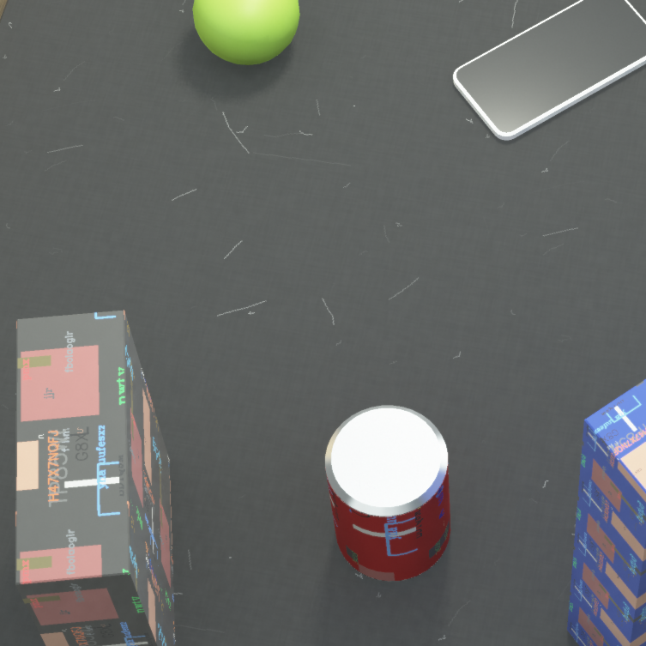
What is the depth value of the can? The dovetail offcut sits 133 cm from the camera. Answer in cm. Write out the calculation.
Real size ≈ 7.2 cm
Edges: (330, 496), (449, 491)
Apparent size = √((449 - 330)² + (496 - 491)²) = 119 px
Focal length ≈ 2190 px
Depth = focal length · real size / apparent size = 2190 · 7.2 / 119 = 132.5 cm
